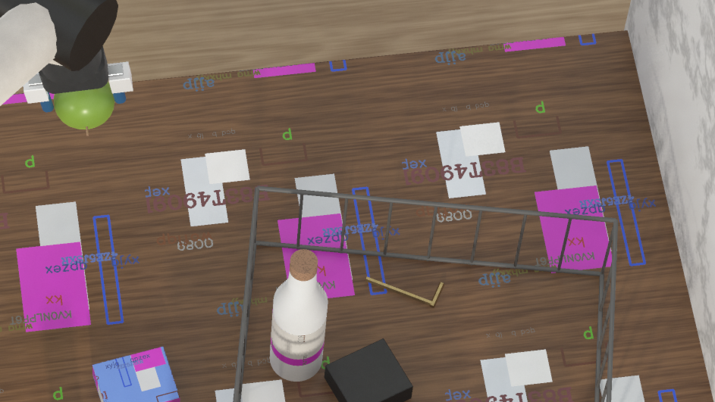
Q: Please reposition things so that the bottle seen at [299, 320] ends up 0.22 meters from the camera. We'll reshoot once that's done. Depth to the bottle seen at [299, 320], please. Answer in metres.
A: 3.46
